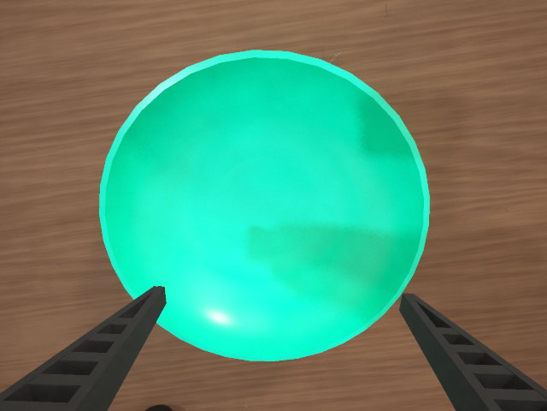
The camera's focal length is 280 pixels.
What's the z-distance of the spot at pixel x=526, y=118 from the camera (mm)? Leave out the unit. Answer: 177
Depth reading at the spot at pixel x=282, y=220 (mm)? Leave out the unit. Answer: 193
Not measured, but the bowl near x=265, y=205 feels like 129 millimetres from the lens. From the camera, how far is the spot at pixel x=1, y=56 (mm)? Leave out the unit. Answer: 166
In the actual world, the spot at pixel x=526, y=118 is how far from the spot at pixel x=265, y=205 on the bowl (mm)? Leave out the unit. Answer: 175
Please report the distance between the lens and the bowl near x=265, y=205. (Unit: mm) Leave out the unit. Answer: 189
